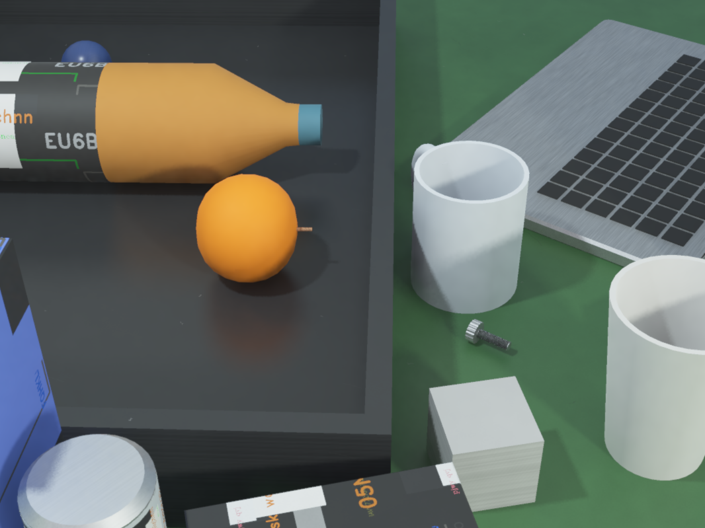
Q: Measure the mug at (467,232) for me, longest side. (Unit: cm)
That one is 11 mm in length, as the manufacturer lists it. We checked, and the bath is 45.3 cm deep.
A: I think there's been a mix-up: it looks like 11.1 cm, not 11 mm.
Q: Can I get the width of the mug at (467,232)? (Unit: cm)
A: ~6.9 cm
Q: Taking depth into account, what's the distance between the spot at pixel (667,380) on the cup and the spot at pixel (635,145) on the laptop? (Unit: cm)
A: ~33.8 cm
